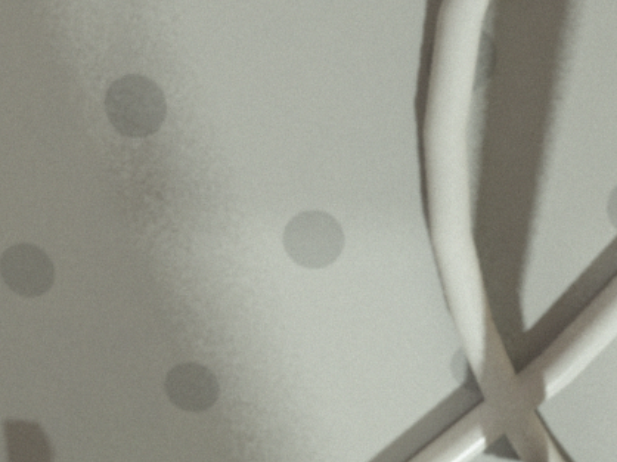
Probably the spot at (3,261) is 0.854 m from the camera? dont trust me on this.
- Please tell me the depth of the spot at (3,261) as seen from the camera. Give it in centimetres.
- 10.9 cm
